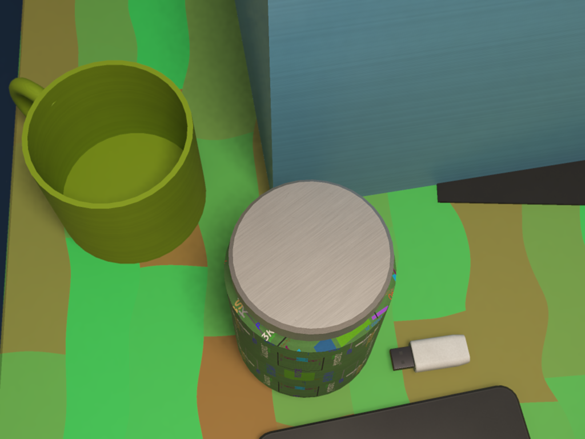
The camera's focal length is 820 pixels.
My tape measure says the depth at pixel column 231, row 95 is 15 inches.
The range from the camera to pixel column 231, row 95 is 15 inches.
